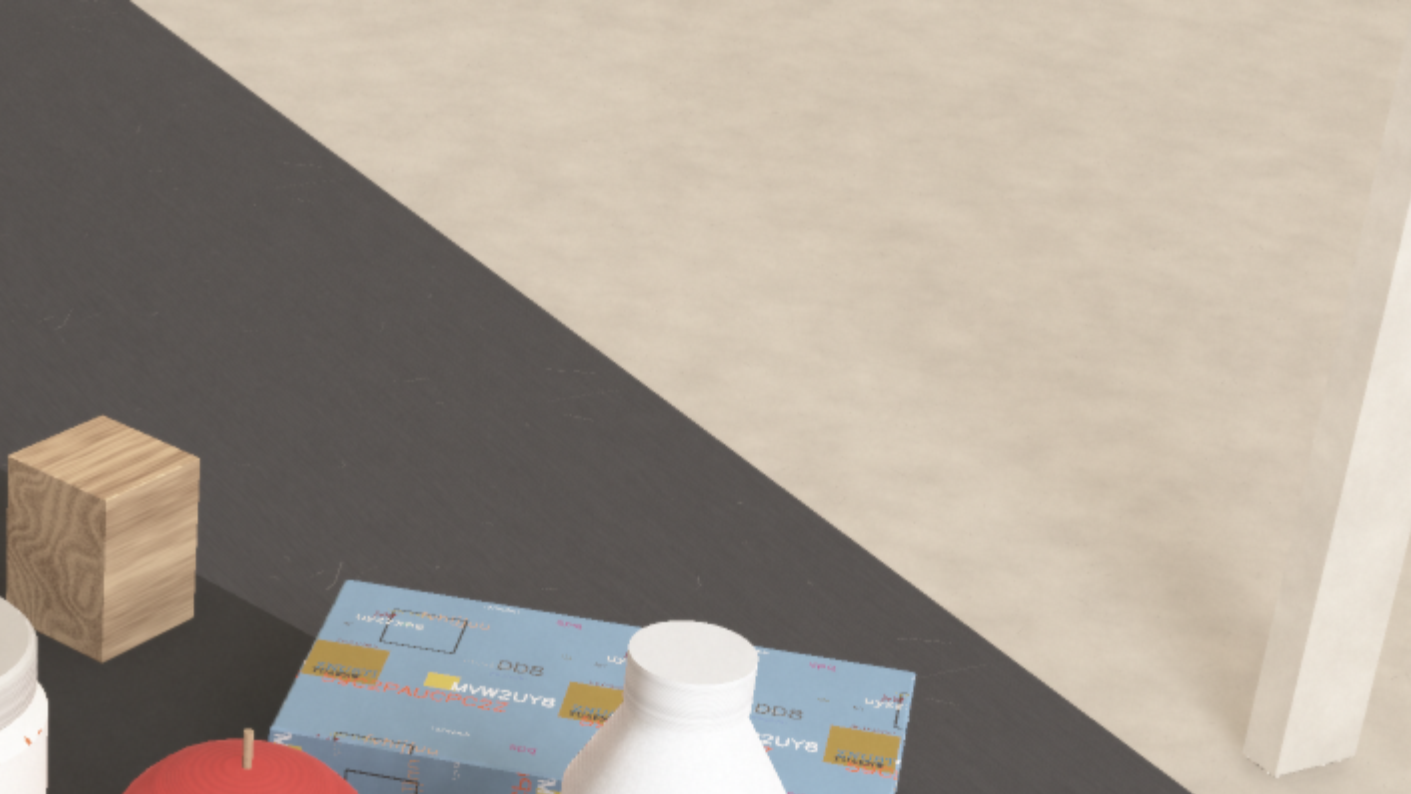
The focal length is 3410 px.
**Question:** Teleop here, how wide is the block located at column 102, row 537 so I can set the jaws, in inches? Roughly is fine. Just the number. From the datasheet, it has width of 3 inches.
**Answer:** 3

